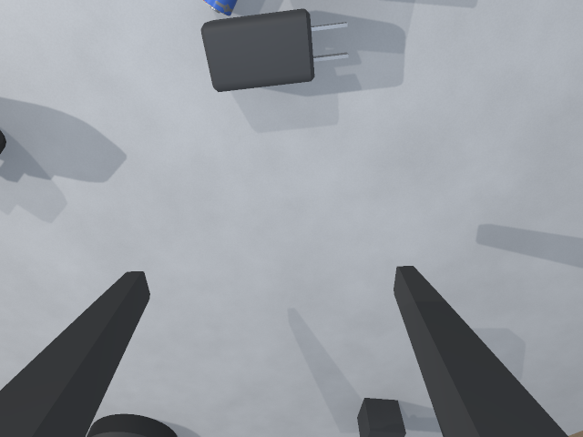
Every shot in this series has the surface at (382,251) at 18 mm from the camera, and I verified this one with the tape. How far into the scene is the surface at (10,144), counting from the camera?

207 mm

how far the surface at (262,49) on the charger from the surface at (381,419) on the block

312 mm

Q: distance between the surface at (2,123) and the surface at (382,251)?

239 mm

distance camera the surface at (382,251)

18 mm can't be right. It looks like about 246 mm.

